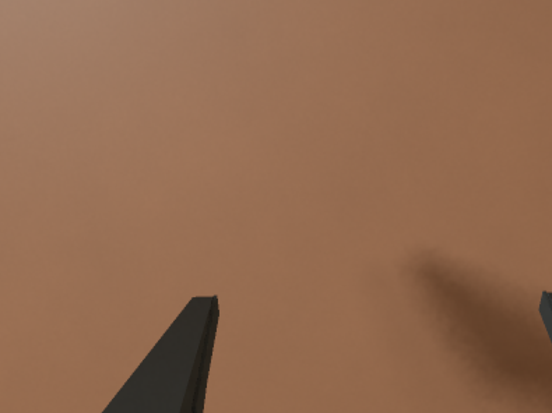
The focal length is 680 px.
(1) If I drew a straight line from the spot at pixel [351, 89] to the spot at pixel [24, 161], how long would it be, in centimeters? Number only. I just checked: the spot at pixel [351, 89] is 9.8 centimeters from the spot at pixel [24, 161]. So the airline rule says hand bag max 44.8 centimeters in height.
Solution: 9.8
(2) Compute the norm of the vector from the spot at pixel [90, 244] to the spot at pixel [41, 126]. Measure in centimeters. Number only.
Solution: 3.8
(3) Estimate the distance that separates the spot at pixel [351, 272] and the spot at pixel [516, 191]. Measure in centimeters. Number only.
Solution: 5.5
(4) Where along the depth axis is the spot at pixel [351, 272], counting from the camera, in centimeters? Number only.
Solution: 20.8
